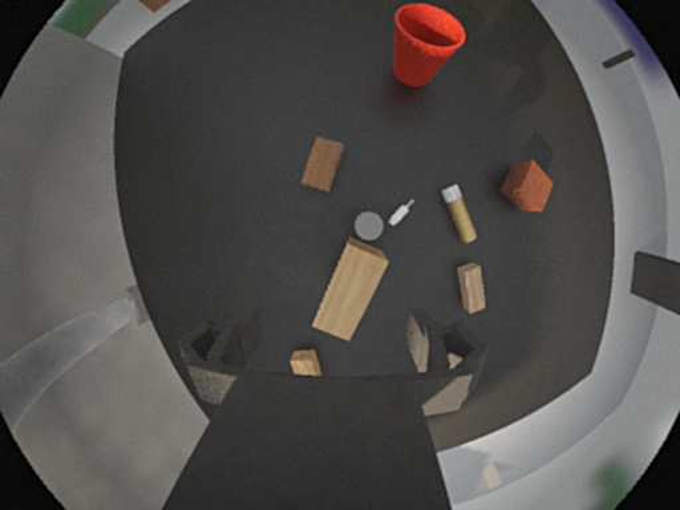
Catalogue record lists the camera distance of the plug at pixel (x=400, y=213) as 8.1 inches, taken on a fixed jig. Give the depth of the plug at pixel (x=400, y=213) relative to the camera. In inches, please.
The stated value is 8.1 inches.

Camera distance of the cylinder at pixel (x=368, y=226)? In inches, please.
6.2 inches.

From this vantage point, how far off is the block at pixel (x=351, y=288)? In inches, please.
7.1 inches.

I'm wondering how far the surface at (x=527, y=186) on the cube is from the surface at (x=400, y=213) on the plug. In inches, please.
5.2 inches

